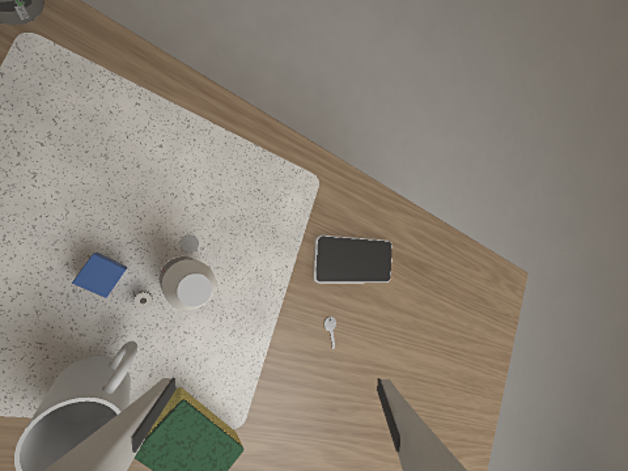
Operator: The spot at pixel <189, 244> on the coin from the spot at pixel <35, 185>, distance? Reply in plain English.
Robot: I get 158 millimeters.
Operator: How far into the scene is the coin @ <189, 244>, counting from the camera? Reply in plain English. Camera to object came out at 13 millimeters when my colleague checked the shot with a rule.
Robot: It looks closer to 389 millimeters, so I'd double-check that 13 millimeters.
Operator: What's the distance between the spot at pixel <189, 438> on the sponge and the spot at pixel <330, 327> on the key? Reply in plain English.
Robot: The distance is about 228 millimeters.
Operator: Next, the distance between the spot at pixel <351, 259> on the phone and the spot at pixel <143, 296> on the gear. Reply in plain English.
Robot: Straight line: 291 millimeters.
